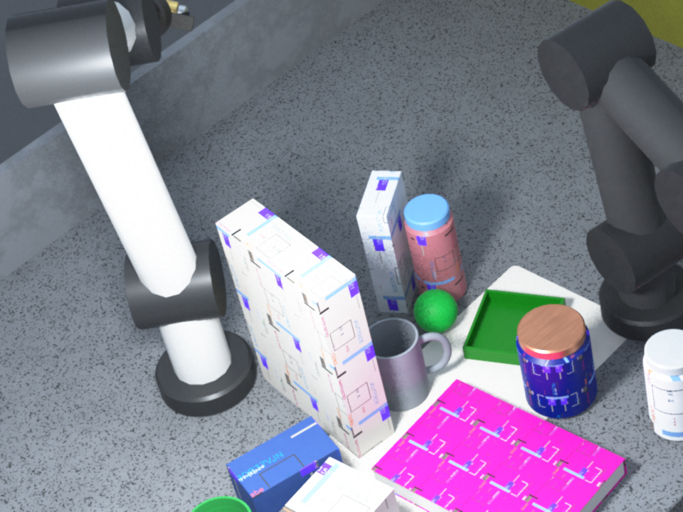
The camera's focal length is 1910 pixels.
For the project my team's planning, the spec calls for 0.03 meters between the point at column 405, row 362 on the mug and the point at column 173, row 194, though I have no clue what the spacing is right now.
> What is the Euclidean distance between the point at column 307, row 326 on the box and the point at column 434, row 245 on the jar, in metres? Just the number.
0.27
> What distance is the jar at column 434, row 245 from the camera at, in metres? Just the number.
2.43
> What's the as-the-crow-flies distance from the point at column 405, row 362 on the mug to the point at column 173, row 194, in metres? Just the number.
0.59
